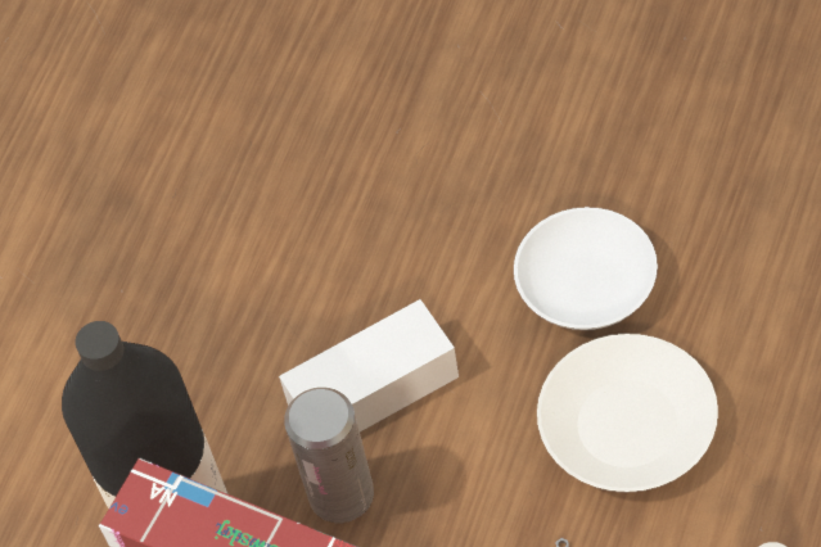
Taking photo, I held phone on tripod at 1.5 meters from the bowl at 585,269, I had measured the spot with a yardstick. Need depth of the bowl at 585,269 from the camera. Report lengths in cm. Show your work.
Distance = 150.0 cm (your figure)
So the depth is 150.0 cm.
